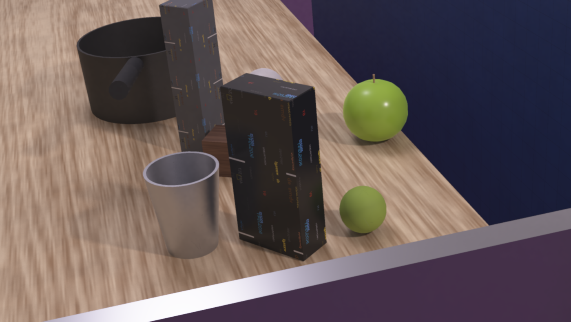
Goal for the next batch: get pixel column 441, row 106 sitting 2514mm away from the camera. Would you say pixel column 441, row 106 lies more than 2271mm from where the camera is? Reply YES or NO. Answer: NO
